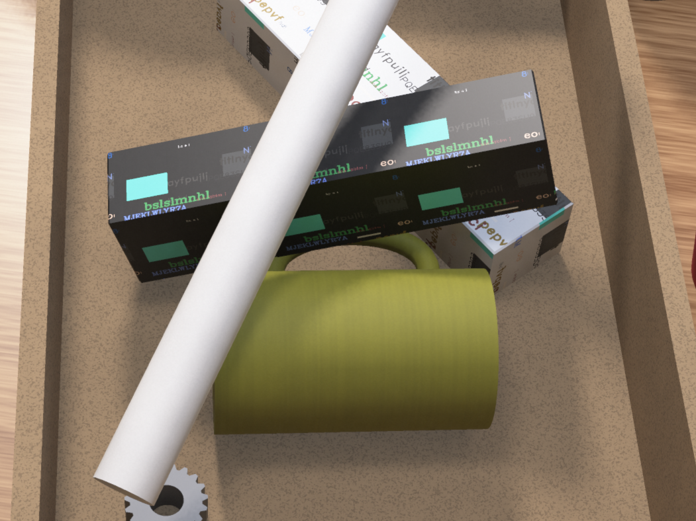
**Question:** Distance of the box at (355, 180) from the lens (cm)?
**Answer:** Roughly 72.4 cm.

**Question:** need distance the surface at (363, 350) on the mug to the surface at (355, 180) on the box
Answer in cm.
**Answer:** Just about 7 cm.

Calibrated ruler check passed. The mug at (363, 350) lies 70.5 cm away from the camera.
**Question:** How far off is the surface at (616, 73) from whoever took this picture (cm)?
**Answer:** The depth is 78.9 cm.

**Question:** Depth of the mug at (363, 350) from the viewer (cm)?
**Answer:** It's 70.5 cm away.

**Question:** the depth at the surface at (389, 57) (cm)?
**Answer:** 82.5 cm.

